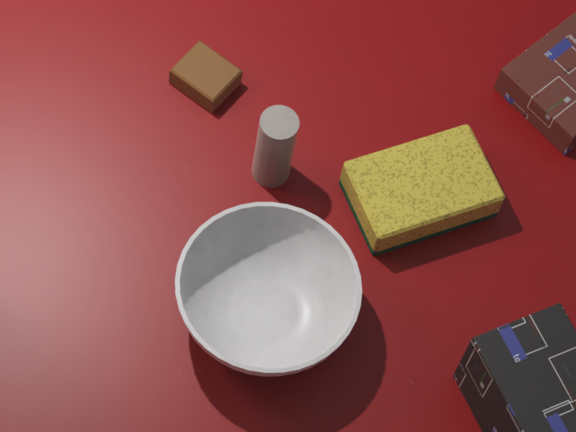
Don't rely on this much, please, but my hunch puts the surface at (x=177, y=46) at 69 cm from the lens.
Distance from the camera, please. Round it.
The camera is 121 cm from the surface at (x=177, y=46).
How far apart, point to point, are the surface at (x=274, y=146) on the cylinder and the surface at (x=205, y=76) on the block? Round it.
Around 10 cm.
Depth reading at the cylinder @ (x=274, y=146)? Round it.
The depth is 111 cm.
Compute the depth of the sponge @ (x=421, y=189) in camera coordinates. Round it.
That's 114 cm.
